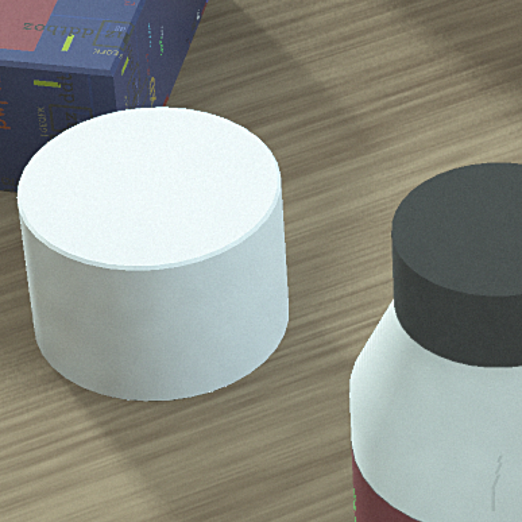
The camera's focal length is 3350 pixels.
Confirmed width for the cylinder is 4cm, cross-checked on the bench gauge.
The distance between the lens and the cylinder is 50.7cm.
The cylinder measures 4cm across.
